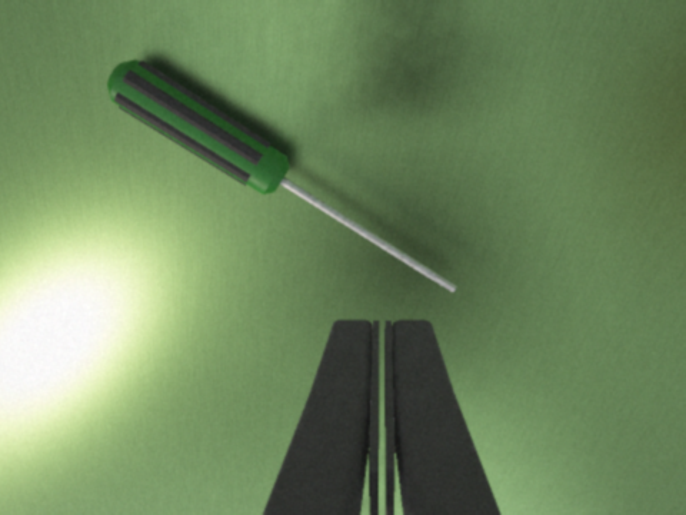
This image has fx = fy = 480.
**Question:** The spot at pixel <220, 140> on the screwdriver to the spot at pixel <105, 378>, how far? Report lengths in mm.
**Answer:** I get 157 millimeters.

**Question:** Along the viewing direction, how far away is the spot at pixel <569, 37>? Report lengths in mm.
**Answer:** About 152 millimeters from the camera.

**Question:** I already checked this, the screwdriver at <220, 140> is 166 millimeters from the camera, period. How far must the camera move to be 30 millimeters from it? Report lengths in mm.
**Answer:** It works out to 136 millimeters.

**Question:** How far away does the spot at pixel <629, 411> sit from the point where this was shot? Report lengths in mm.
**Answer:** 229 millimeters from the camera.

